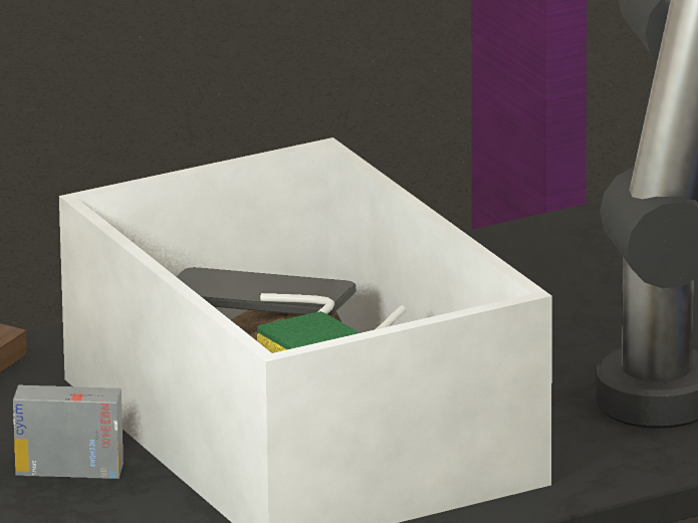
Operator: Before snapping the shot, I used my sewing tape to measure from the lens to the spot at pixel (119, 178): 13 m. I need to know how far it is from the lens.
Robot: 13 m.
